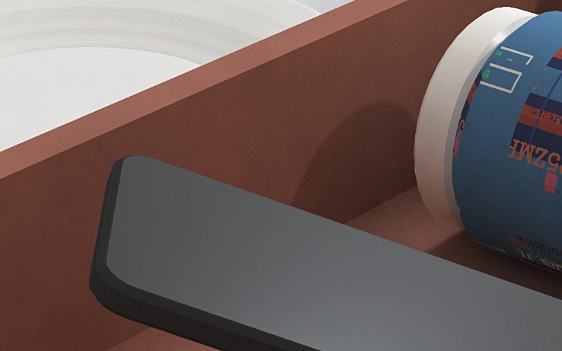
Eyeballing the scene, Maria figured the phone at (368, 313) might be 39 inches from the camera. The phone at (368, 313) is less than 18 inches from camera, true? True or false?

false

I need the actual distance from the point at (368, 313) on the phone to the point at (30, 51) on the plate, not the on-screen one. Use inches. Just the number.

15

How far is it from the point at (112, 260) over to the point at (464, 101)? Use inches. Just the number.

9

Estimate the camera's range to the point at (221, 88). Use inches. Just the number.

28

